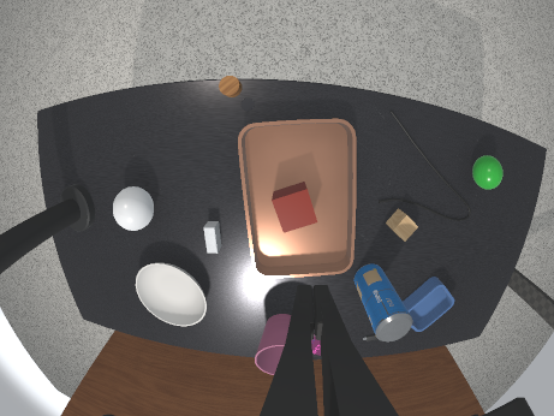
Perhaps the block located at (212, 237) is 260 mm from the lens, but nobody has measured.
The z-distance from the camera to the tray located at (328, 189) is 344 mm.
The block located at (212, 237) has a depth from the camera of 347 mm.
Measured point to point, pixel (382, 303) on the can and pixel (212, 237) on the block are 255 mm apart.
